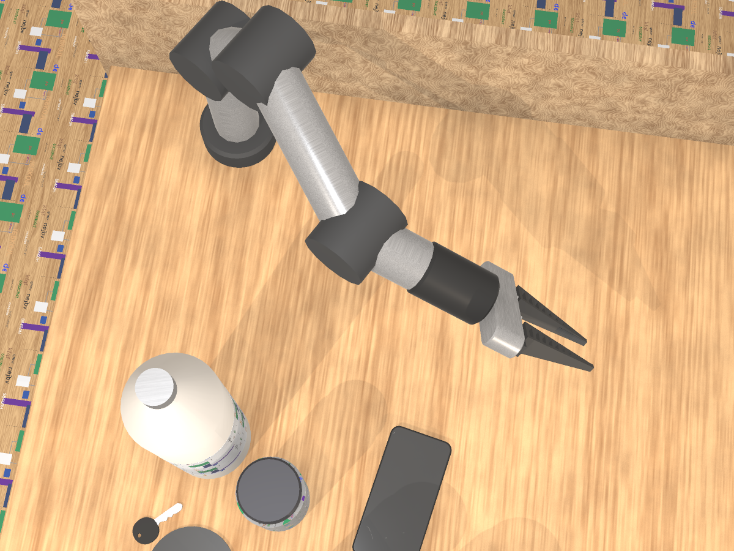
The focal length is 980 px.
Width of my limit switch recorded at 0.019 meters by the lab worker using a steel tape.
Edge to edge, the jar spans 0.065 meters.
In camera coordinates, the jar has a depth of 0.918 meters.
